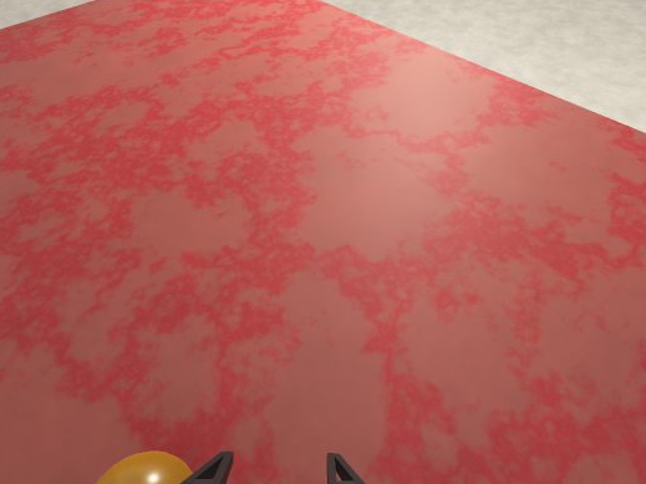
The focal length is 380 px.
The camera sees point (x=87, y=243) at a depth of 10.6 in.
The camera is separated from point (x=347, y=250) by 9.7 in.
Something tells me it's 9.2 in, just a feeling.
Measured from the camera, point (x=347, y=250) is 9.7 in away.
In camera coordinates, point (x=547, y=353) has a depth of 7.7 in.
